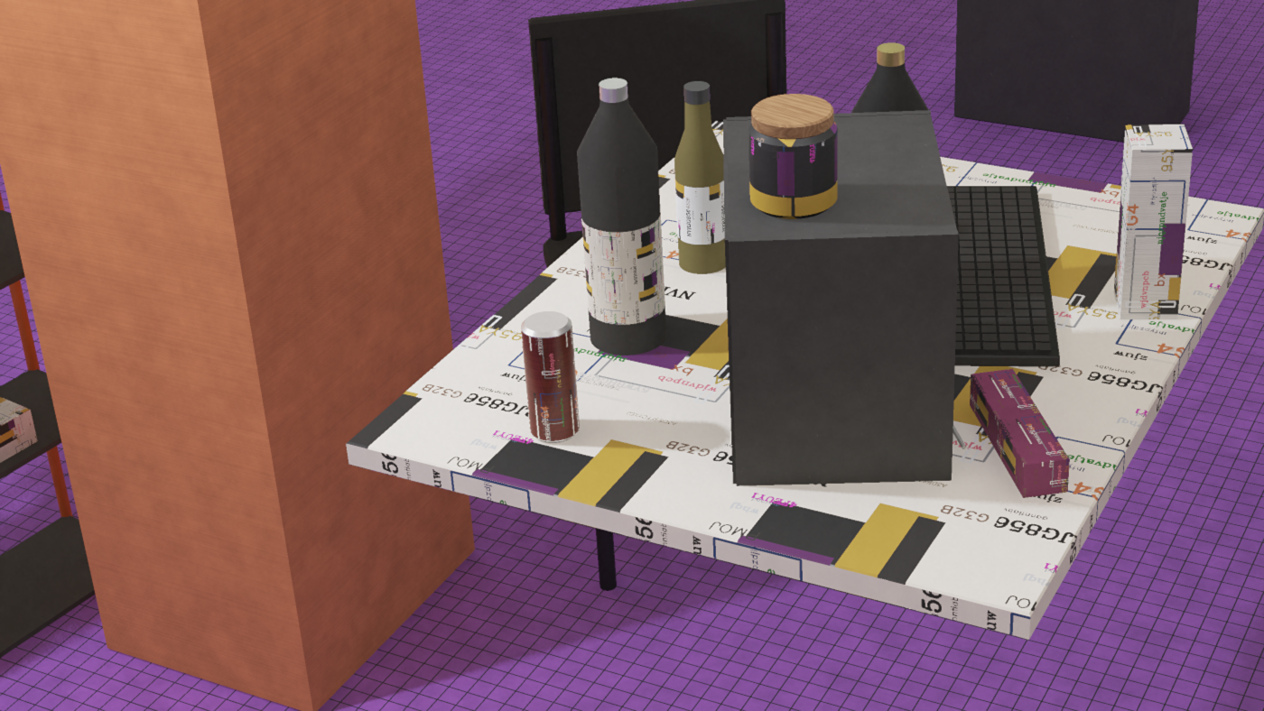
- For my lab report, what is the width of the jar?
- 0.3 ft
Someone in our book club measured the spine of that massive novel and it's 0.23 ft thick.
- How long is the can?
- 0.5 ft
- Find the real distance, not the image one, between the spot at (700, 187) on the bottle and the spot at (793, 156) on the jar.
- 1.6 ft
